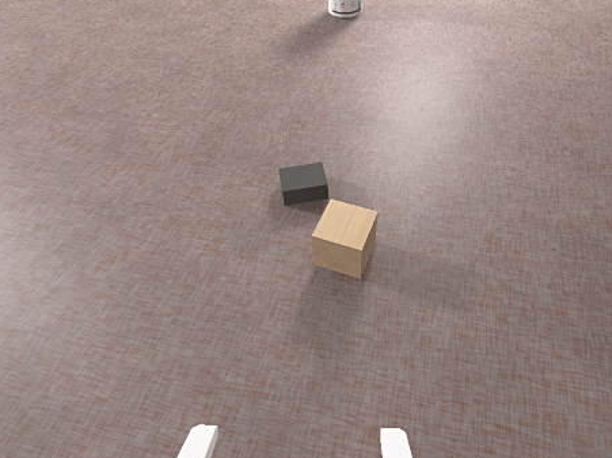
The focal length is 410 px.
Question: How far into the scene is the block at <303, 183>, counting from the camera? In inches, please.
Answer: Maybe 15.7 inches.

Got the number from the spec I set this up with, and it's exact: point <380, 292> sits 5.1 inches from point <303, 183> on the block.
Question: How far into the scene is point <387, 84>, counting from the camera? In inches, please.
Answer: It's 20.8 inches away.

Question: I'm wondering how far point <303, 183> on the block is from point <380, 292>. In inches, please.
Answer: Straight line: 5.1 inches.

